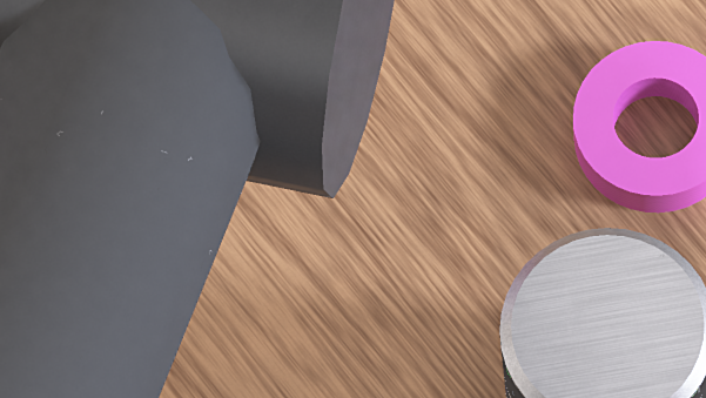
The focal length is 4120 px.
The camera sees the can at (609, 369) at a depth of 1398 mm.
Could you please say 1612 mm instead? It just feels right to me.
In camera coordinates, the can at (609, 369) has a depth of 1398 mm.
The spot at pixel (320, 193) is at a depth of 1157 mm.
